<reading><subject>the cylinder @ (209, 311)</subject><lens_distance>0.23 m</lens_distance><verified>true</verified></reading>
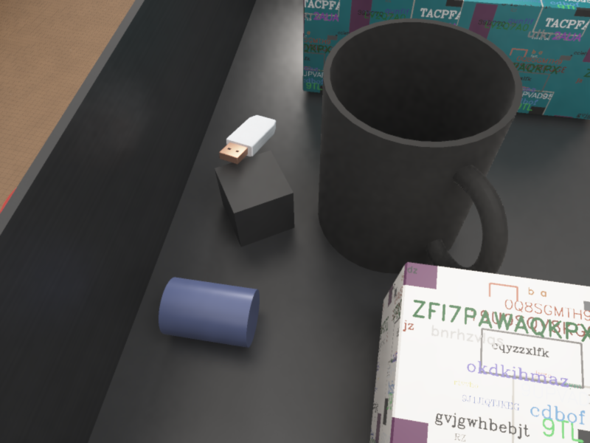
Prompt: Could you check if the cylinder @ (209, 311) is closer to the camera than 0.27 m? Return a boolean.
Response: true

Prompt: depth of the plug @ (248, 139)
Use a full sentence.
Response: The distance from the camera to the plug @ (248, 139) is 0.279 m.

